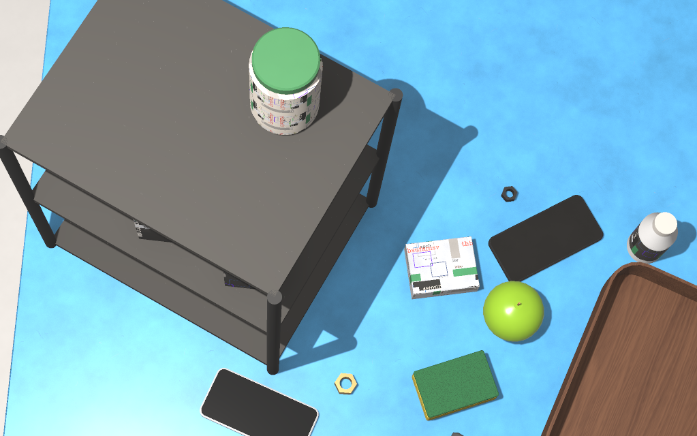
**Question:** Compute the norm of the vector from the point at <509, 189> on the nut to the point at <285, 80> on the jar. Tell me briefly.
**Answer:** It's about 2.1 feet.

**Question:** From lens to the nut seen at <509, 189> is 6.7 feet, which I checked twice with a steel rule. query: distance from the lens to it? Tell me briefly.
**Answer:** It's 6.7 feet.

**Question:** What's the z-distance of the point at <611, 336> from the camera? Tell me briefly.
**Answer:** The camera is 6.5 feet from the point at <611, 336>.

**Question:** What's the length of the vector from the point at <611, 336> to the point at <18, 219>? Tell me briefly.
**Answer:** Straight line: 3.9 feet.

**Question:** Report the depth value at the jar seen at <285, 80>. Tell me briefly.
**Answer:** That's 4.9 feet.

